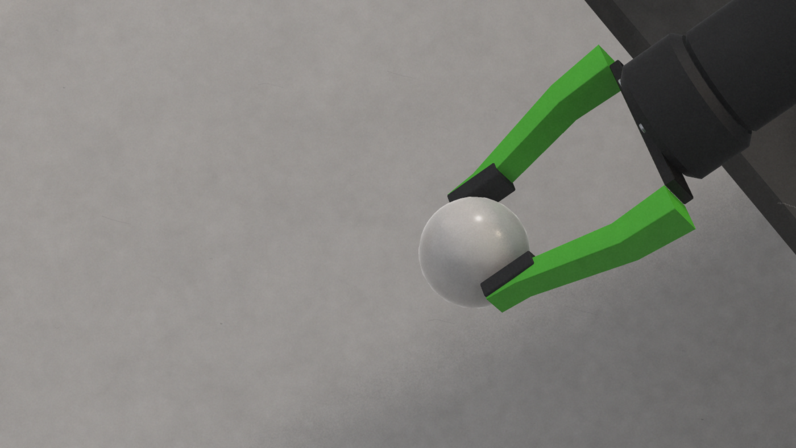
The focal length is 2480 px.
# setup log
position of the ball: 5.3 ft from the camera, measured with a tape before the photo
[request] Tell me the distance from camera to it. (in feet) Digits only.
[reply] 5.3
